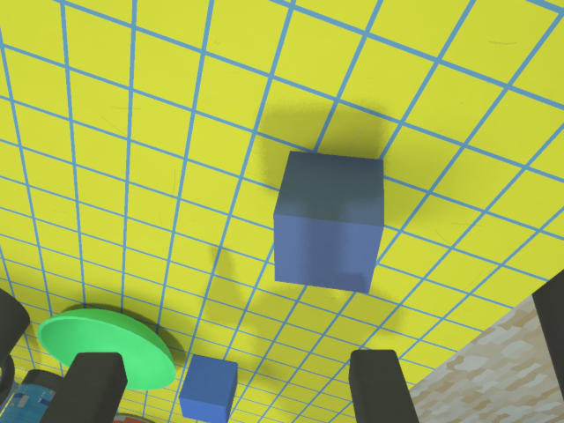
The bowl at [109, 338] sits 349mm from the camera.
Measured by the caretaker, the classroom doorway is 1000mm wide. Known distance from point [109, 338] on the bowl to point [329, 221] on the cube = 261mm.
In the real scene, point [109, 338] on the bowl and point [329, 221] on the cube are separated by 261mm, point to point.
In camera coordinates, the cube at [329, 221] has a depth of 165mm.
